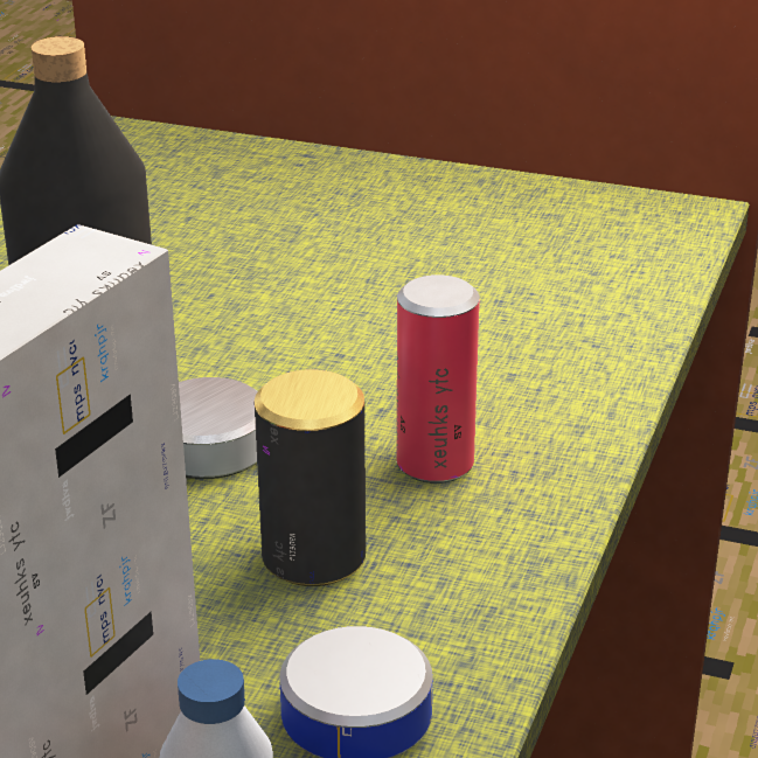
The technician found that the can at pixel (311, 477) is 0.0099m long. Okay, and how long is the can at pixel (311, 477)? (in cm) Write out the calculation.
0.0099m can't be right, so I'll go by the picture.
Distance ≈ 107.9 cm
Edge pixels: (308, 370), (314, 585)
Apparent span = √((314 - 308)² + (585 - 370)²) = 215 px
Focal length ≈ 1770 px
Actual span = distance × apparent span / focal length = 107.9 × 215 / 1770 = 13.1 cm
